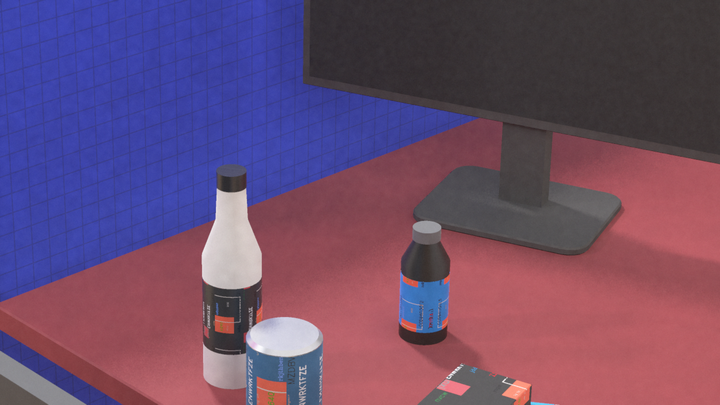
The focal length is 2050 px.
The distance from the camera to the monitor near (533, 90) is 2.4 m.
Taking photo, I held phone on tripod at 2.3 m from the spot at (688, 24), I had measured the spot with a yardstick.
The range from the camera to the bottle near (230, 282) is 2 m.
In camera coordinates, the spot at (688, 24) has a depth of 2.3 m.
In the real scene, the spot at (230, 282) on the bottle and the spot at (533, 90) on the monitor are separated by 0.5 m, point to point.
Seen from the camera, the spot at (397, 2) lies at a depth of 2.4 m.
